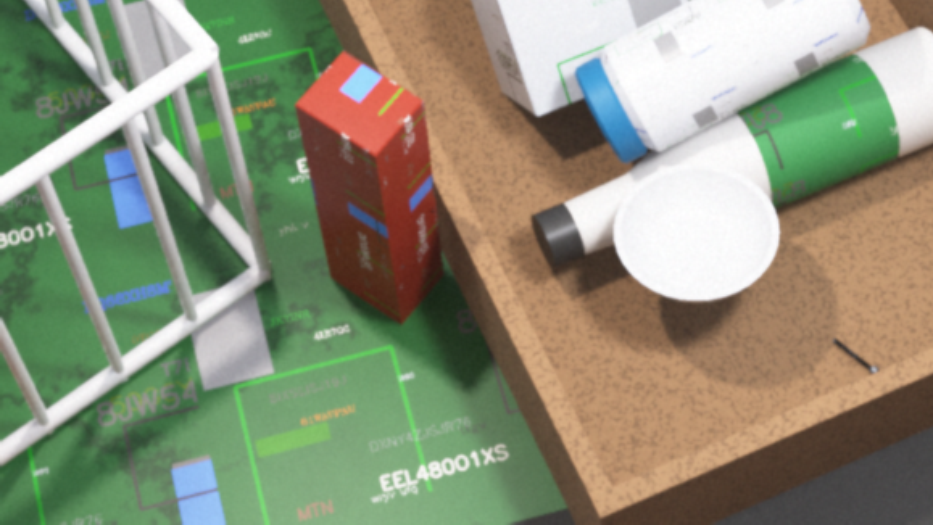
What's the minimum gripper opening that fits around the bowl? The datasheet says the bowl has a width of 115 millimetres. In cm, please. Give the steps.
True size ≈ 11.5 cm (as stated)
There's nothing to calculate: the width is 11.5 cm.
